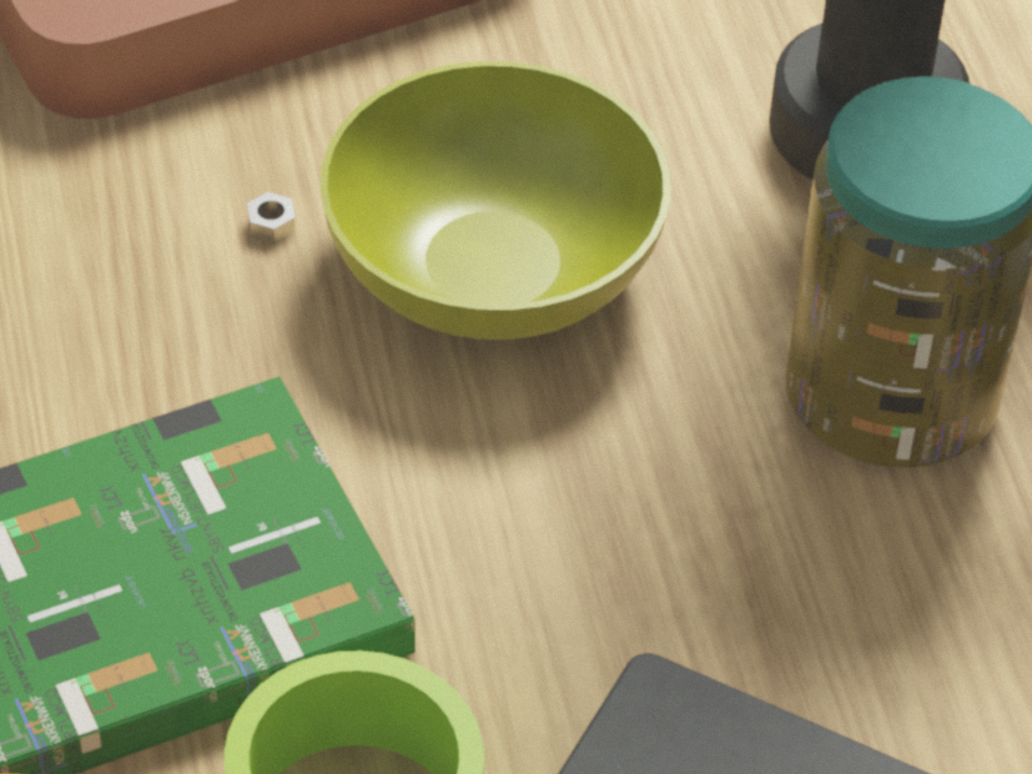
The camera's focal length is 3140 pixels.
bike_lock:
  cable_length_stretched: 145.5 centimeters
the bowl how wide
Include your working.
Distance from the camera ≈ 131.2 cm
Edges: (322, 200), (669, 200)
Span in the image = 669 - 322 = 347 px
Real span = distance from the camera × span in the image / focal length = 131.2 × 347 / 3140 = 14.5 cm
